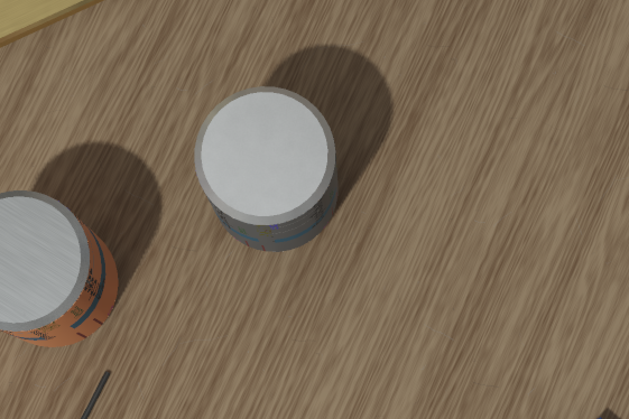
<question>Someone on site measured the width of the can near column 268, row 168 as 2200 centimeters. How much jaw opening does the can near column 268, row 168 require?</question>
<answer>About 7.2 centimeters, going by the photo. Is 2200 centimeters a typo?</answer>
